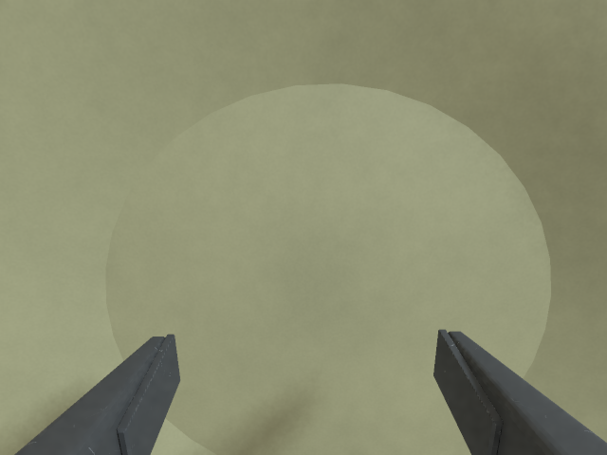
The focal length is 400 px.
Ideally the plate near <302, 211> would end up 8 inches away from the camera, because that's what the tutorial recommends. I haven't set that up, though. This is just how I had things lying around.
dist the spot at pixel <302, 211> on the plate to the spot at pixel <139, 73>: 2 inches.
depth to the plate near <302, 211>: 4 inches.
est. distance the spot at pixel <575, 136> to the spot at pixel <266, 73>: 3 inches.
